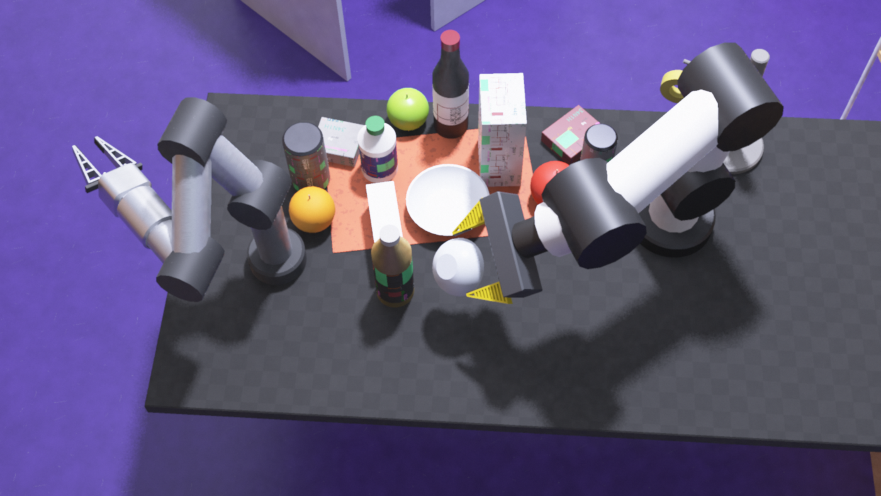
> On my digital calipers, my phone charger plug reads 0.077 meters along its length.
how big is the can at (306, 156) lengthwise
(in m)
roughly 0.11 meters
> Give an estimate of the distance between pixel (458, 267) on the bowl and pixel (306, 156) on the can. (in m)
roughly 0.32 meters
